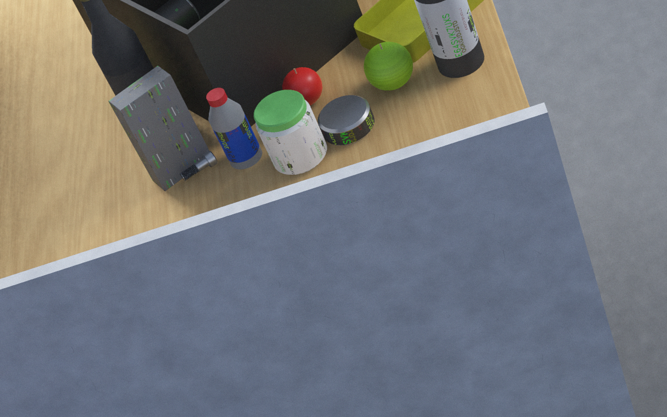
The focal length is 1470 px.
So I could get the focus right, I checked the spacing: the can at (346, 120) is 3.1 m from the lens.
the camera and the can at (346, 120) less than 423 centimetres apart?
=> yes
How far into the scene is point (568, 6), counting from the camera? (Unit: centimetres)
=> The camera sees point (568, 6) at a depth of 497 centimetres.
